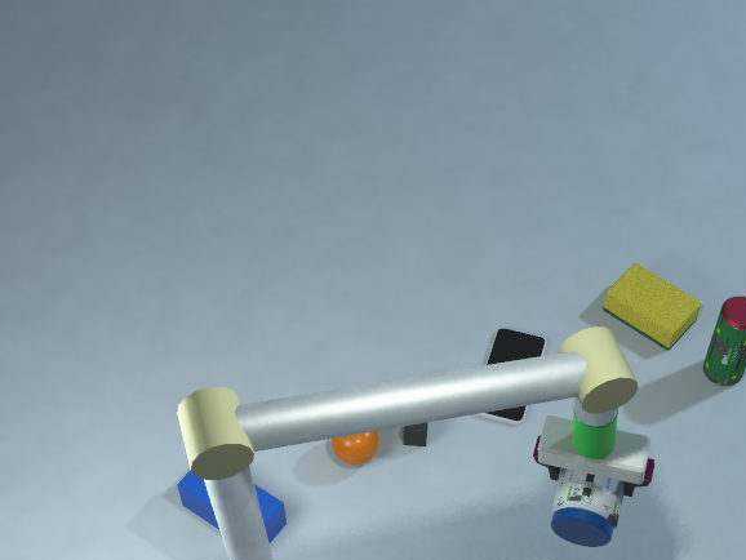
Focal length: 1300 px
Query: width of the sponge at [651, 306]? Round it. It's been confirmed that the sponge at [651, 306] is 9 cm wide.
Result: 9 cm
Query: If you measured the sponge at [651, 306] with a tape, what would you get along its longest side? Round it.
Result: 13 cm
